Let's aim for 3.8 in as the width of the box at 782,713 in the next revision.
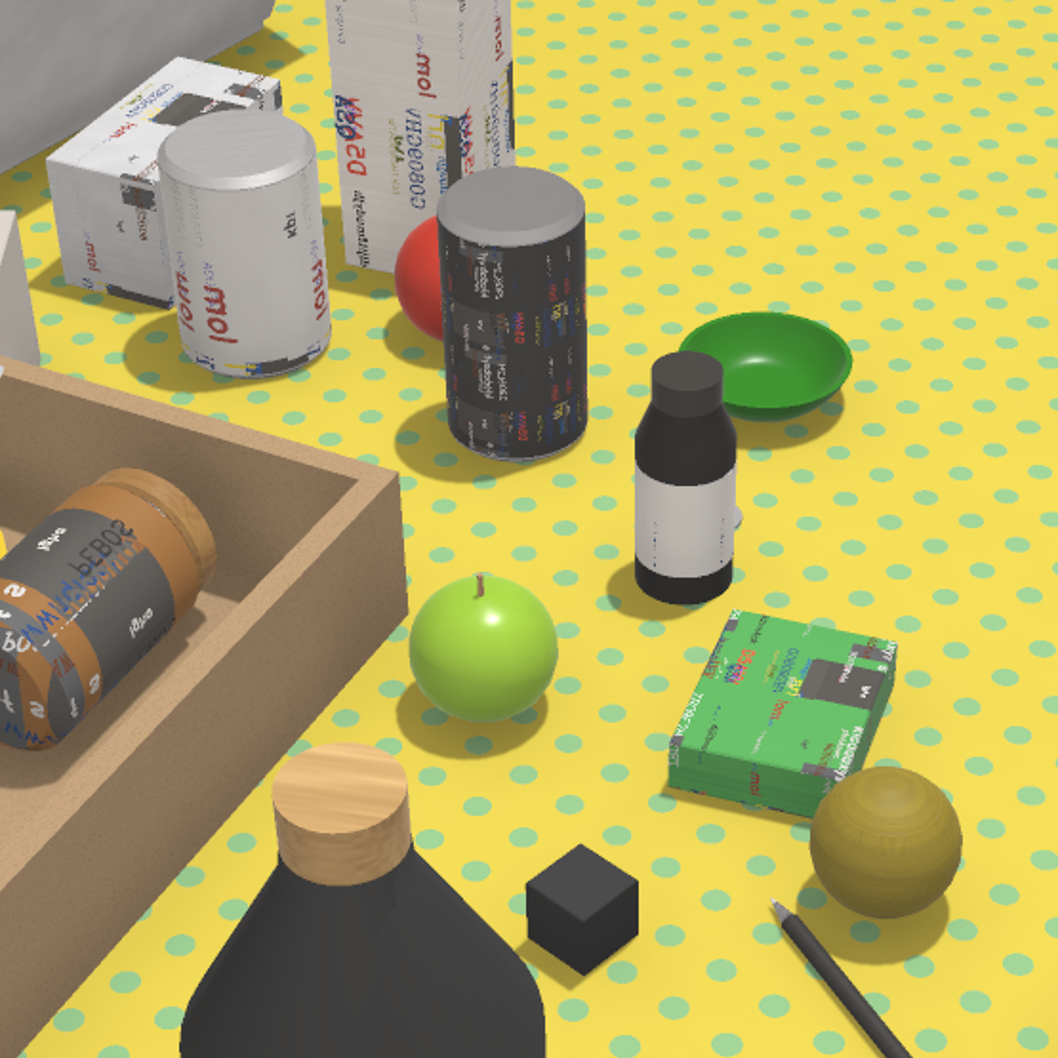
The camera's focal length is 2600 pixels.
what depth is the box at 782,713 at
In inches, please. I'd say 40.6 in.
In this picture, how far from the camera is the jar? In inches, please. Looks like 40.2 in.
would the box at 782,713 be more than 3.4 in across No.
